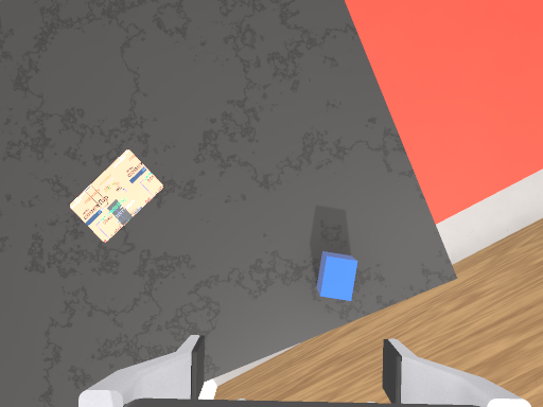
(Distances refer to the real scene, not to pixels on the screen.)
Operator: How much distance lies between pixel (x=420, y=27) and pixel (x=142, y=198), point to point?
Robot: approx. 33.5 cm
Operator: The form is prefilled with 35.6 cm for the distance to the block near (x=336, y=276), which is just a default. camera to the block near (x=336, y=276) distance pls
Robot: approx. 35.3 cm
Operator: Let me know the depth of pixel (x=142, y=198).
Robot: approx. 38.2 cm
